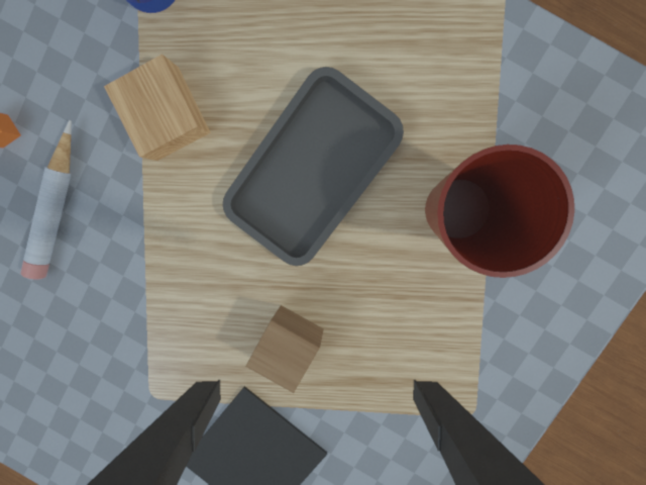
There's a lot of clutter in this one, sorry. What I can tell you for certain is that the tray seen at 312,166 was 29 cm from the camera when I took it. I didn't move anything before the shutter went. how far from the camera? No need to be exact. 29 cm
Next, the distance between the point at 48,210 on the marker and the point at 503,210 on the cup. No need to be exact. roughly 35 cm
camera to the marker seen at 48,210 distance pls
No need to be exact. roughly 30 cm
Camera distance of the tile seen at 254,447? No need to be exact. roughly 32 cm
